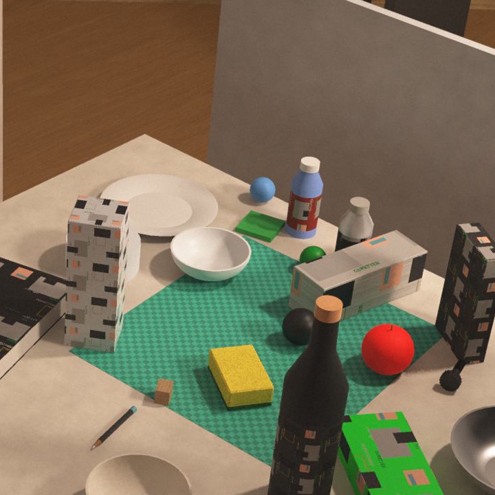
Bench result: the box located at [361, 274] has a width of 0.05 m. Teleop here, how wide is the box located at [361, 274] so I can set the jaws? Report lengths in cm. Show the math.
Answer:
Real size = 5.0 cm (your figure)
So the width is 5.0 cm.
